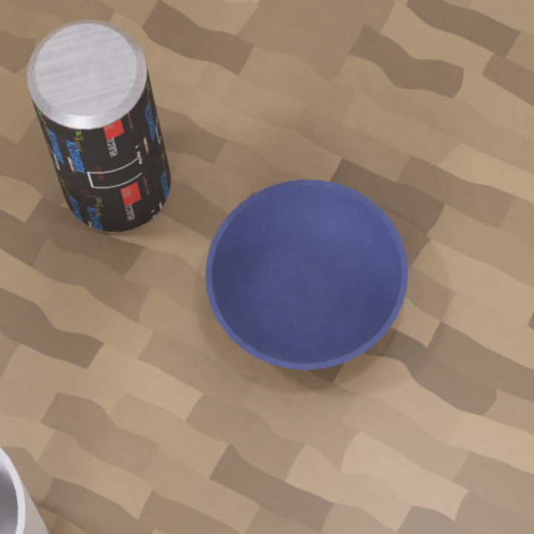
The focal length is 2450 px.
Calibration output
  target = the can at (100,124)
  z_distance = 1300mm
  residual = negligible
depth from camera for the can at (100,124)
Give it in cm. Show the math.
Distance from the camera = 130.0 cm (your figure)
No estimate is needed, so the answer is 130.0 cm.
